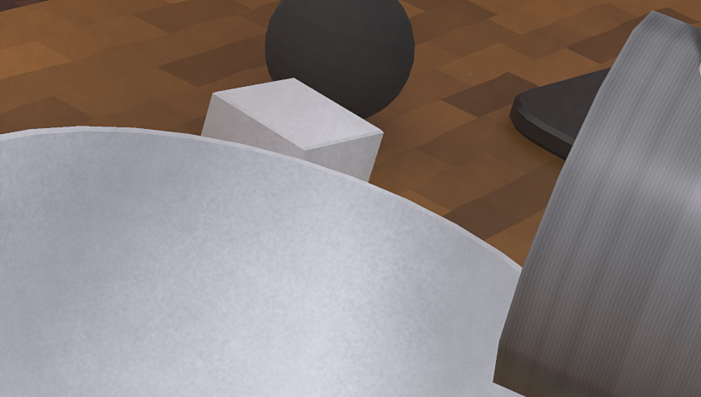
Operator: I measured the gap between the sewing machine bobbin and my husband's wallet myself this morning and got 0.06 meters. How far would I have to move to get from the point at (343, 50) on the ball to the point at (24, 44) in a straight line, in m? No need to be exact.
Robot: 0.12 meters.
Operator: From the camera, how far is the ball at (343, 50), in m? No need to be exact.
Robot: 0.73 meters.
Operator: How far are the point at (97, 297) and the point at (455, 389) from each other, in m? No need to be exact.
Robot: 0.1 meters.
